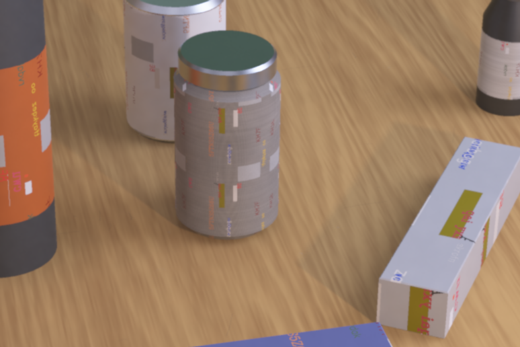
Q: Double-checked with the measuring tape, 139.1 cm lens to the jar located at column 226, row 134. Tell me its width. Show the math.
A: Depth ≈ 139.1 cm, as given
Endpoints: (175, 134), (279, 134)
Size in the image = 279 − 175 = 104 px
Focal length ≈ 1820 px
True size = depth × size in the image ÷ focal length = 139.1 × 104 ÷ 1820 = 7.9 cm
